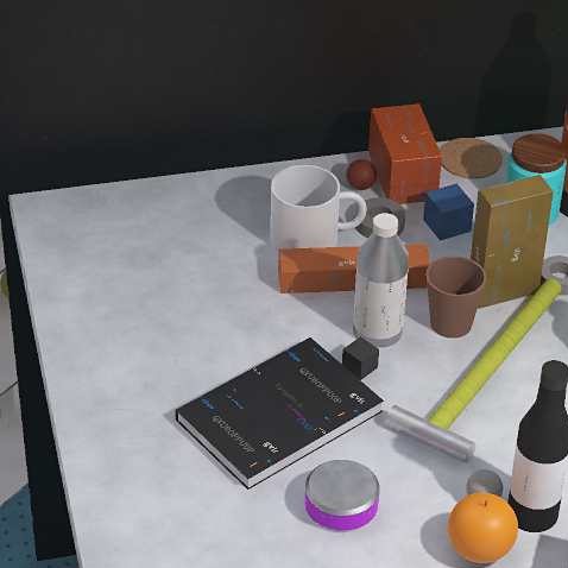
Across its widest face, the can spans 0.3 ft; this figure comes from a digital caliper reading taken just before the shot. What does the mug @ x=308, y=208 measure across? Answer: 0.5 ft
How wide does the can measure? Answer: It's 0.3 ft.
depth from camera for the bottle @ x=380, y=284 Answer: 8.3 ft.
